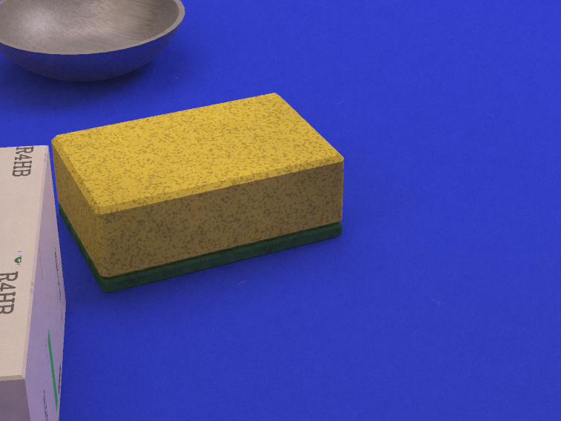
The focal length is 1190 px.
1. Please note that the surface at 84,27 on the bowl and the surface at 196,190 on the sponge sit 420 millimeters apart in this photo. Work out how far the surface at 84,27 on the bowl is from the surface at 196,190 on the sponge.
420 millimeters
